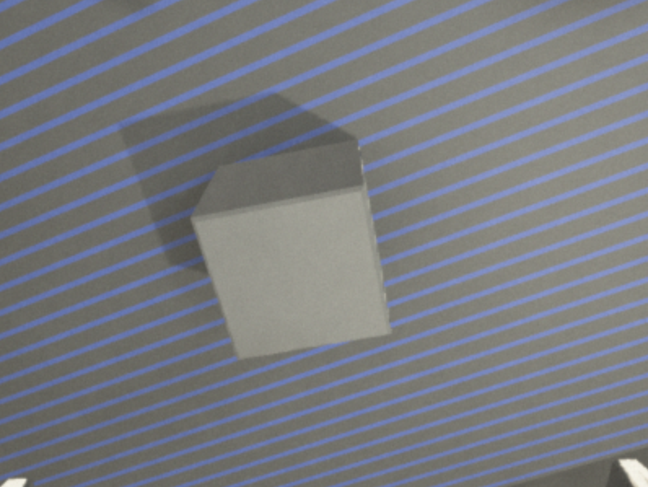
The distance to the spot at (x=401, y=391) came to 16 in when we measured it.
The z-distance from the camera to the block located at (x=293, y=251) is 11 in.
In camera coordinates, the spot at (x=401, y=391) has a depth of 16 in.
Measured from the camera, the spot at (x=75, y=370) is 16 in away.
